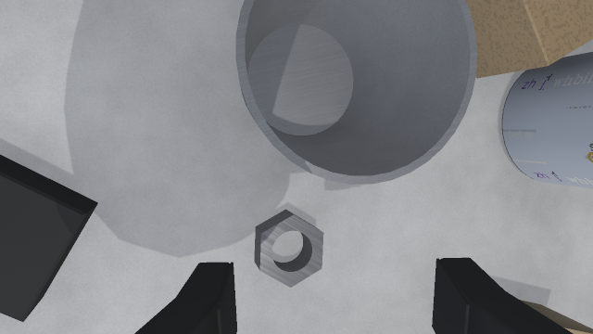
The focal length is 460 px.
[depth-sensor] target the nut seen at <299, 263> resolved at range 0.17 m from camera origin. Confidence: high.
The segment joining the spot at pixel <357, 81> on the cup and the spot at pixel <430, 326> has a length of 0.108 m.
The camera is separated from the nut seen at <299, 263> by 0.17 m.
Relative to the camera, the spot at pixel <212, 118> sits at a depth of 0.165 m.
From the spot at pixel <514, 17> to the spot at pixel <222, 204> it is 0.121 m.
